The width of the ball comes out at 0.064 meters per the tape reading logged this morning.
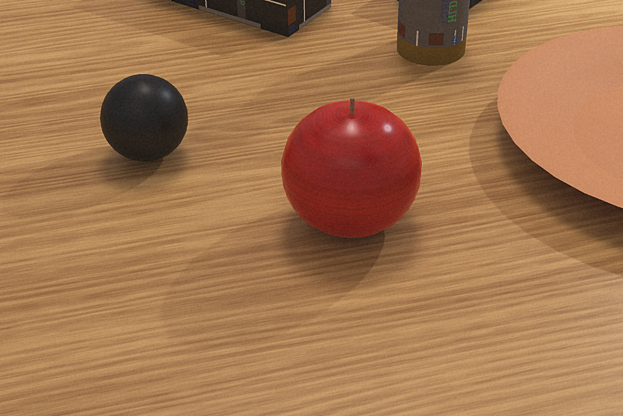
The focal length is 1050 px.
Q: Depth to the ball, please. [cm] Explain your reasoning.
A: Actual span = 6.4 cm (from the question)
Endpoints: (113, 86), (175, 148)
Span in the image = sqrt((175 - 113)**2 + (148 - 86)**2) = 88 px
Distance from the camera = focal length * actual span / span in the image = 1050 * 6.4 / 88 = 76.4 cm
